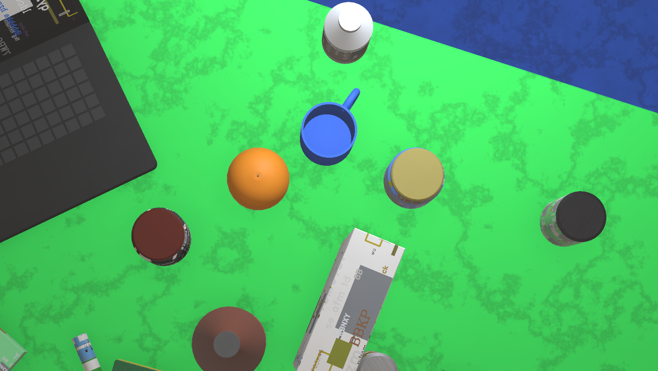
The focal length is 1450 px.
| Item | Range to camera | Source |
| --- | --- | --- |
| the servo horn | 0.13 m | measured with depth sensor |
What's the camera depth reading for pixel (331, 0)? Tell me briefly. Roughly 2.9 m.
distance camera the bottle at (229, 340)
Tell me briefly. 1.66 m from the camera.
